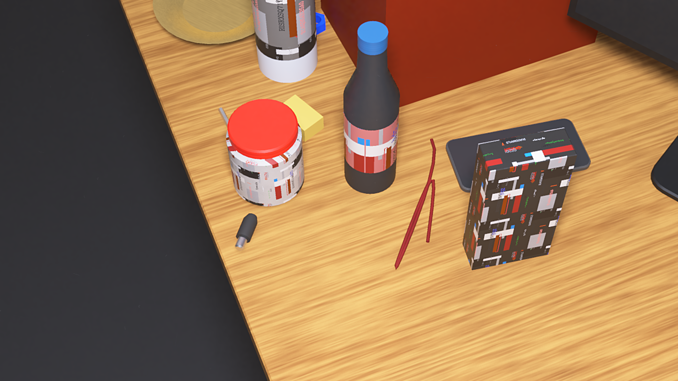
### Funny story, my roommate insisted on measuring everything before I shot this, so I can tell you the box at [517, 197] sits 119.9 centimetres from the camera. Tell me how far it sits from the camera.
119.9 centimetres

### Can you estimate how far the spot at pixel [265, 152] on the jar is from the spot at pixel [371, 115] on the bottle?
14.6 centimetres

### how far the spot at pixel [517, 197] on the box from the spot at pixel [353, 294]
25.6 centimetres

